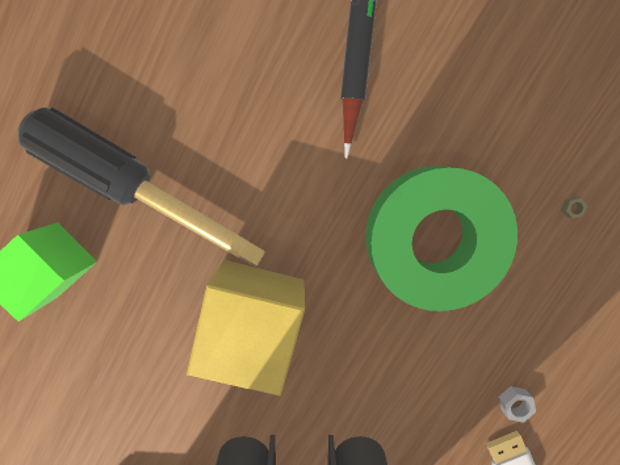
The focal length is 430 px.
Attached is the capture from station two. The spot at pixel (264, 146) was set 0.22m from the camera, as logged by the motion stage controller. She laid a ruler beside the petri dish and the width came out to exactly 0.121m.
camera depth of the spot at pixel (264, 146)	0.22m
